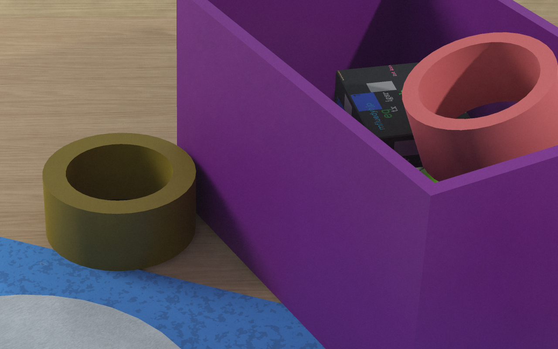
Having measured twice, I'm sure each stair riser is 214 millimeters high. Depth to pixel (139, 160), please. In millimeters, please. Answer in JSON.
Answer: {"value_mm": 1026}
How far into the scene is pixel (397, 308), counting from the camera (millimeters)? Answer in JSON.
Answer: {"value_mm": 810}
